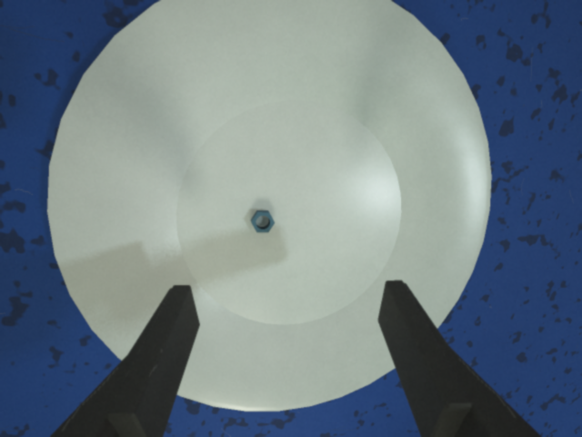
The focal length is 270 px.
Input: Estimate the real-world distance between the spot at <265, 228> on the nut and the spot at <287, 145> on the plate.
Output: About 4 centimeters, straight-line.
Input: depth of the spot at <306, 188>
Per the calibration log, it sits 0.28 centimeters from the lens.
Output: It looks closer to 13.2 centimeters, so I'd double-check that 0.28 centimeters.
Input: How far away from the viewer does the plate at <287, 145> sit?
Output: 12.5 centimeters.
